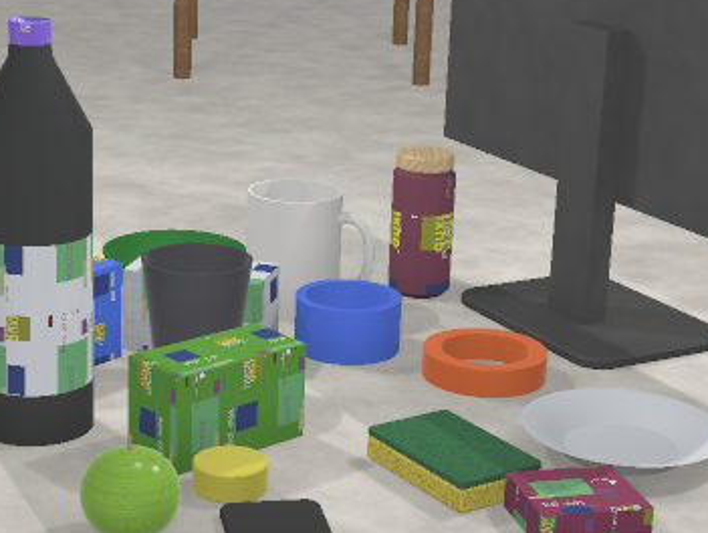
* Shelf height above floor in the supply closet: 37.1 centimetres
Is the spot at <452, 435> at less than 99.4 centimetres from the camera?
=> no
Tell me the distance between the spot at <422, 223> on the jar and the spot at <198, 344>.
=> approximately 39.9 centimetres
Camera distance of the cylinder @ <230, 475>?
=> approximately 115.6 centimetres
